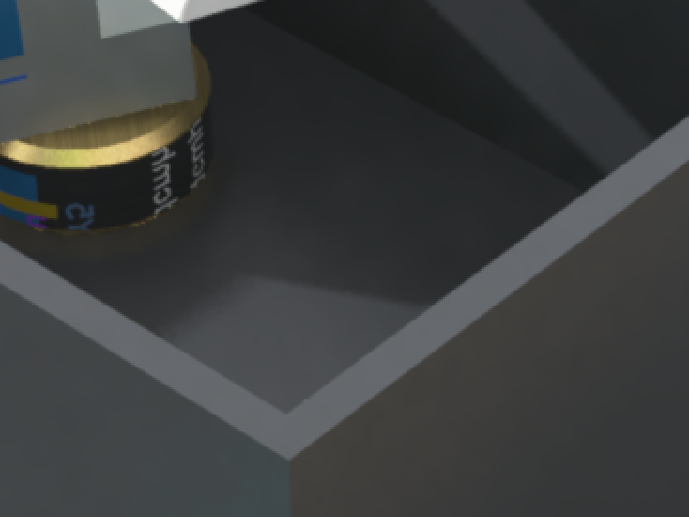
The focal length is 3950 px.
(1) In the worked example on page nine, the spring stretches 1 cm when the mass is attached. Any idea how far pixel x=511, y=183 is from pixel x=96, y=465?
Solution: 32 cm
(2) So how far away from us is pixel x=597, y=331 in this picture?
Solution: 104 cm
